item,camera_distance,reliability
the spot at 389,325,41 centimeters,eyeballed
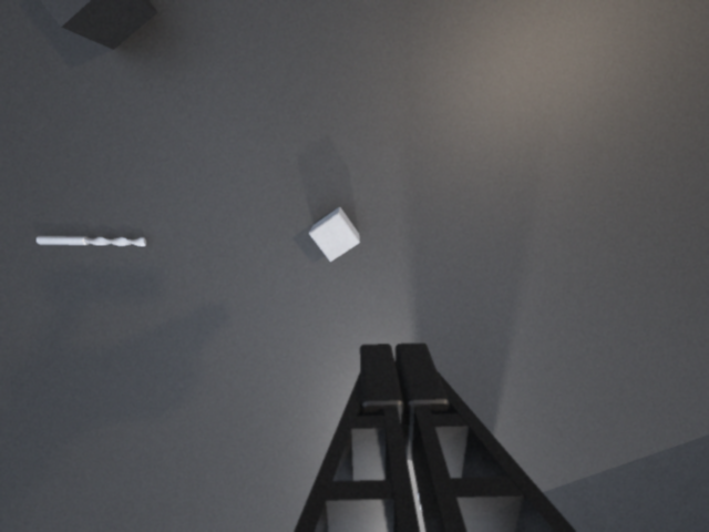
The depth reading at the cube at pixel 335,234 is 23 centimeters.
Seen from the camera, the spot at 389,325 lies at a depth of 30 centimeters.
